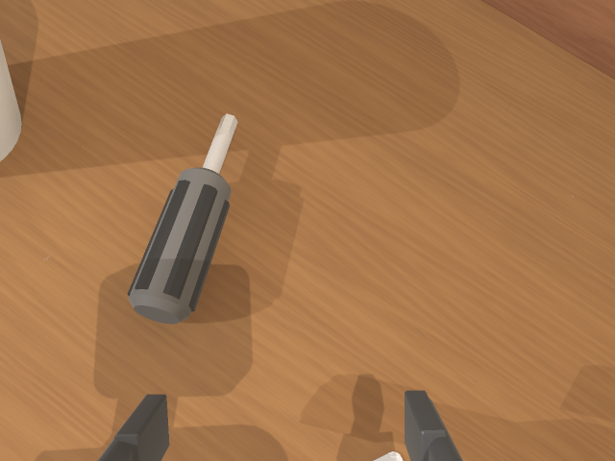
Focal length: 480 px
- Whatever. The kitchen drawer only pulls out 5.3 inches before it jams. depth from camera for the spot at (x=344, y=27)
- around 11.7 inches
